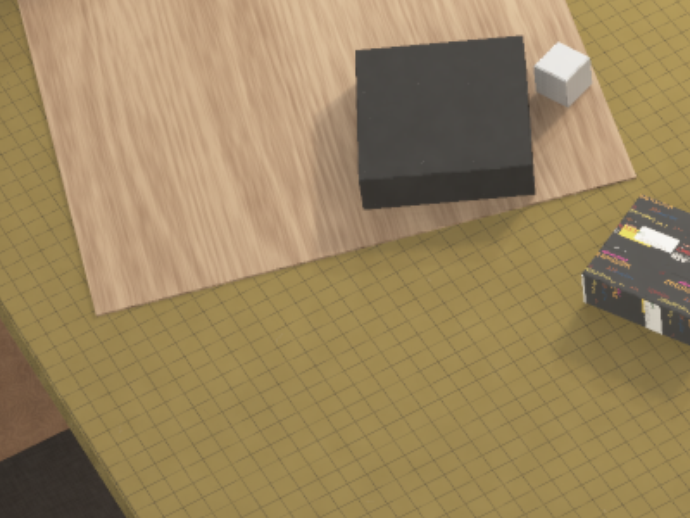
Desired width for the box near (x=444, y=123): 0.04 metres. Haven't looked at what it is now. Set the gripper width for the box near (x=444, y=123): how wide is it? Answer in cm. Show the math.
Distance from the camera: about 227.7 cm
Edge pixels: (358, 130), (528, 115)
Size in pixels = sqrt((528 - 358)^2 + (130 - 115)^2) = 171 px
Focal length: about 3550 px
Real size = distance from the camera * size in pixels / focal length = 227.7 * 171 / 3550 = 11.0 cm
